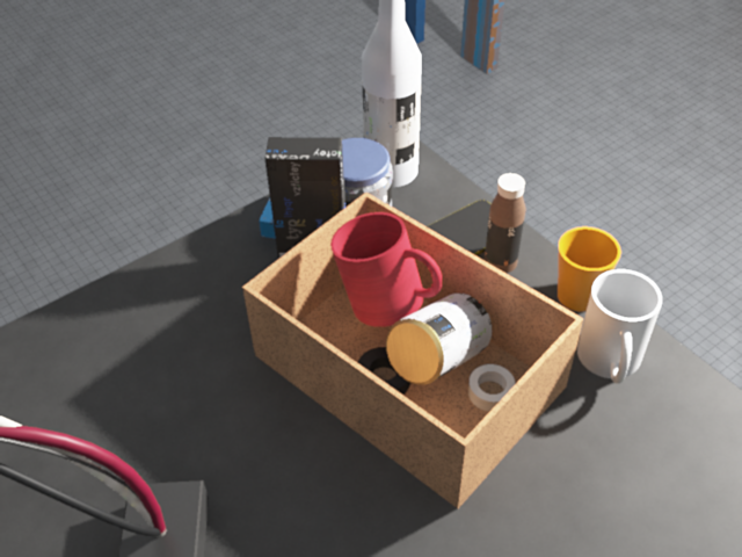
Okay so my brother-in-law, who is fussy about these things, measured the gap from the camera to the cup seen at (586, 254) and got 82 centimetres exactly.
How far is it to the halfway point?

41 centimetres

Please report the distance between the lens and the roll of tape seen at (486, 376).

75.8 centimetres

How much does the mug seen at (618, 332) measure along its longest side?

9.6 centimetres

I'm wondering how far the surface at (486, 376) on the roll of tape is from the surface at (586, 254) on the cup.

16.1 centimetres

